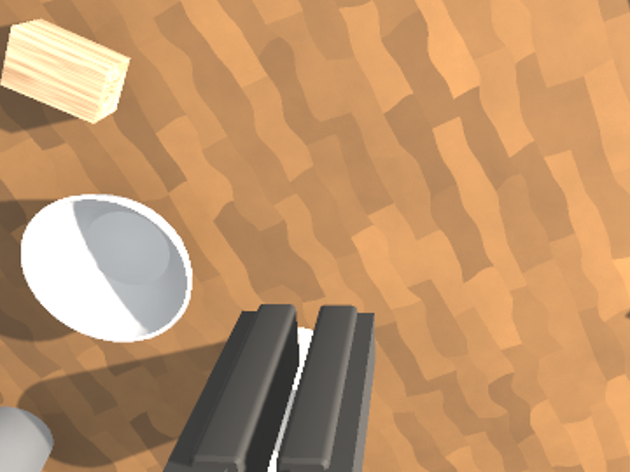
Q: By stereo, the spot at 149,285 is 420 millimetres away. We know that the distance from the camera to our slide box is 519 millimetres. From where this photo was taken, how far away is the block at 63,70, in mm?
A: 340 millimetres
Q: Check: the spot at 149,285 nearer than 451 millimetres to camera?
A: yes
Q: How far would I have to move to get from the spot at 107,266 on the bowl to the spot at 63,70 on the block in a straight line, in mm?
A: 131 millimetres
